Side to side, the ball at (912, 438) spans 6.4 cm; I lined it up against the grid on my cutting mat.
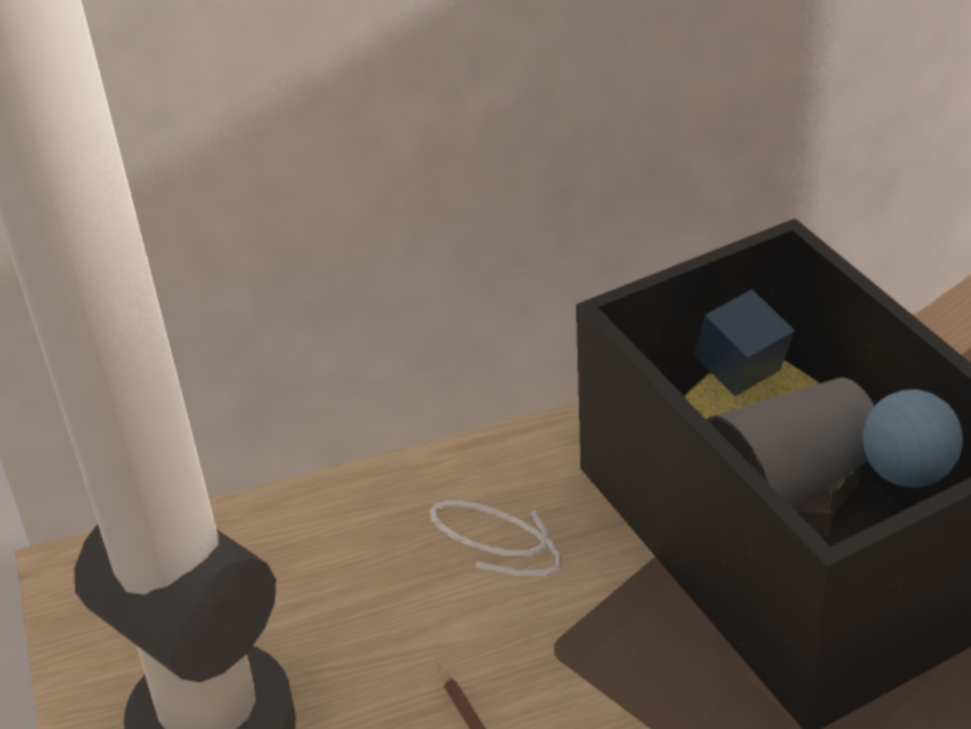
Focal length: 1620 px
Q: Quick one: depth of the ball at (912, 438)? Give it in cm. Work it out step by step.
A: Actual span ≈ 6.4 cm (as stated)
Edge pixels: (864, 438), (961, 438)
Apparent span = 961 - 864 = 97 px
Distance from the camera = focal length × actual span / apparent span = 1620 × 6.4 / 97 = 106.9 cm
